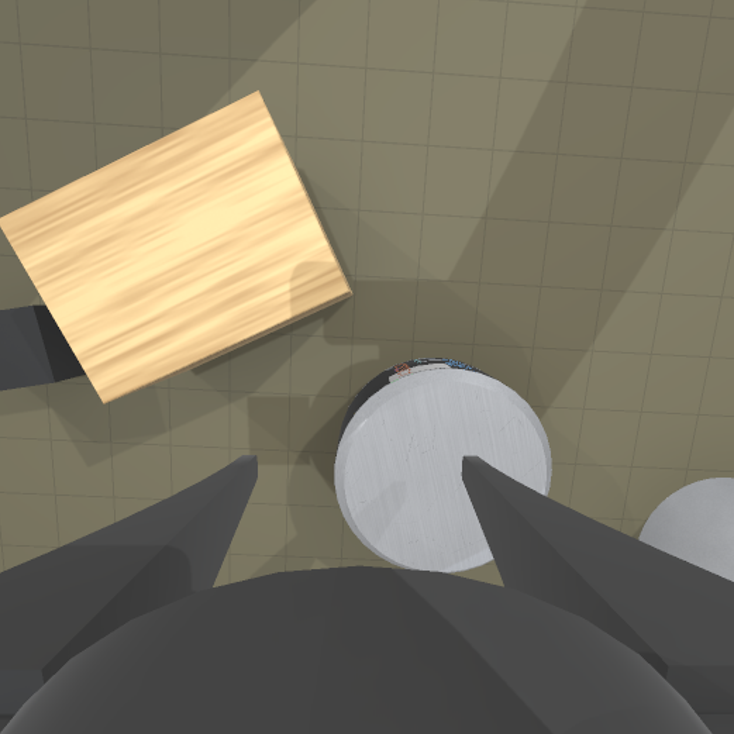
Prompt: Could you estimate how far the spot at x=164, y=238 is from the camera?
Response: That's 10.1 centimetres.

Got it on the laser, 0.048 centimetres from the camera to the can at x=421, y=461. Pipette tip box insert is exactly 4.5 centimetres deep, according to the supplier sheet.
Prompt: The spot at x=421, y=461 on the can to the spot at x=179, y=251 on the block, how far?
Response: 10.6 centimetres

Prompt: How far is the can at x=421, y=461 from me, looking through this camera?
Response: That 0.048 centimetres doesn't fit this picture. I'd estimate 13.7 centimetres.

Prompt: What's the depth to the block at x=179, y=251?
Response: Looks like 10.1 centimetres.

